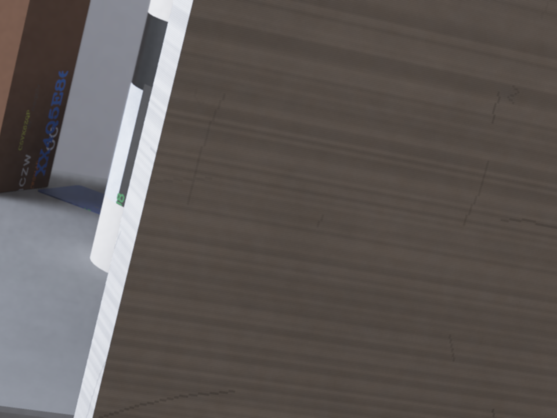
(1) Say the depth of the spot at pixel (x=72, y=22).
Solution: Somewhere near 46 inches.
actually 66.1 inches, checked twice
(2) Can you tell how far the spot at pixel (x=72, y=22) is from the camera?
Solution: 66.1 inches from the camera.
